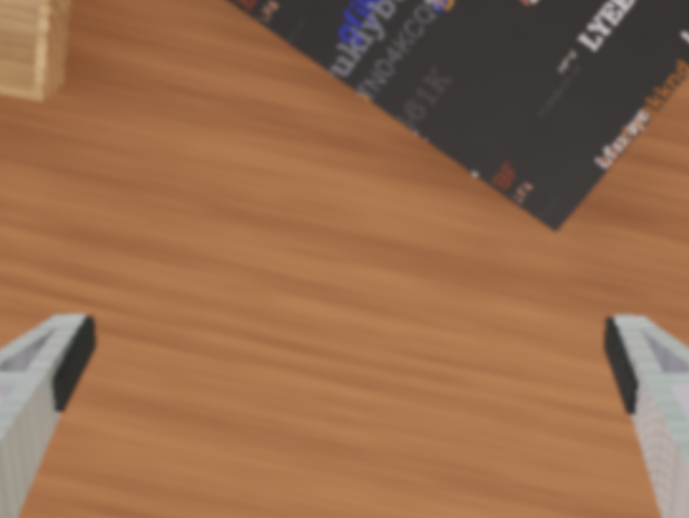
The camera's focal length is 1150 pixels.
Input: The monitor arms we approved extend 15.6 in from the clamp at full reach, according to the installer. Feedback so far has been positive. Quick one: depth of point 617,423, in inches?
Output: 20.3
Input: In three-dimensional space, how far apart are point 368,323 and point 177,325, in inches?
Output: 3.3
